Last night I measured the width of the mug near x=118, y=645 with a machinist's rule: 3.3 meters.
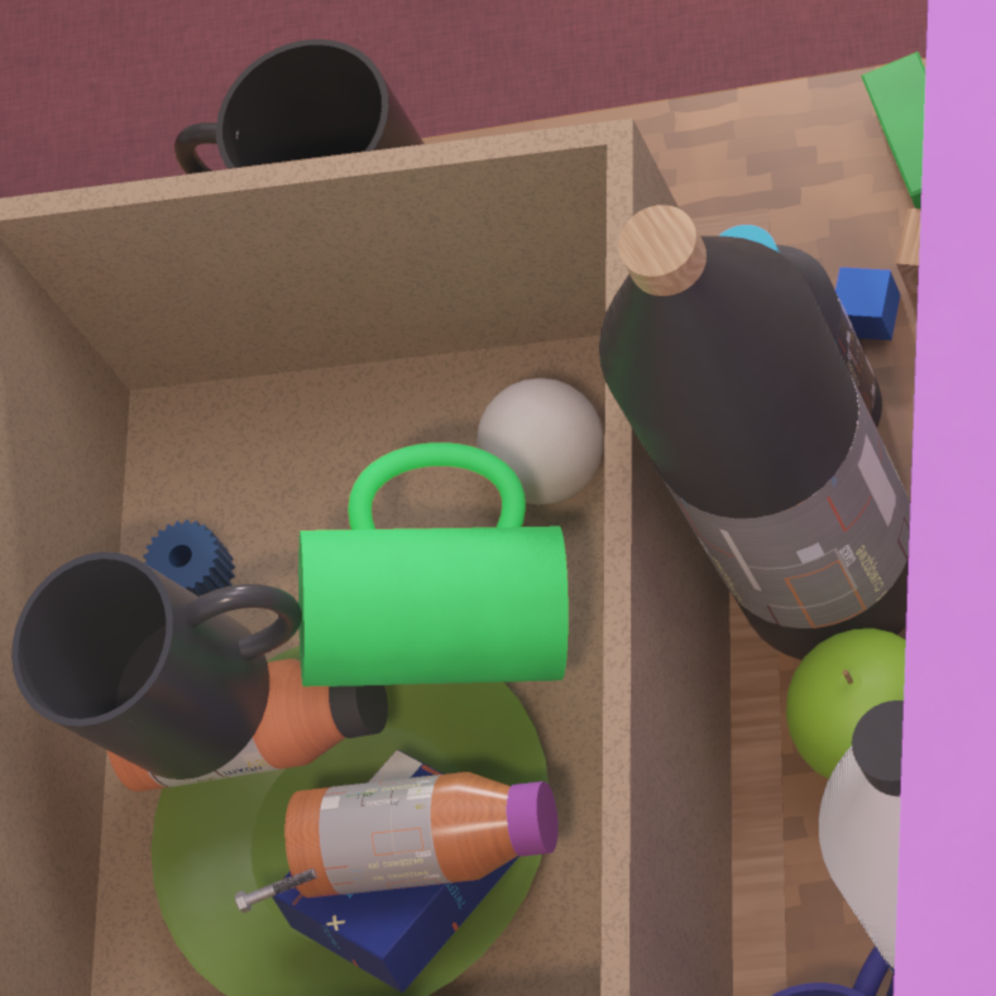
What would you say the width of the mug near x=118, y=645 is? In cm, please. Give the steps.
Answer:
3.3 meters can't be right, so I'll go by the picture.
Distance ≈ 162.0 cm
Edge pixels: (107, 750), (175, 582)
Size in pixels = sqrt((175 - 107)^2 + (750 - 582)^2) = 181 px
Focal length ≈ 3930 px
Real size = distance * size in pixels / focal length = 162.0 * 181 / 3930 = 7.5 cm
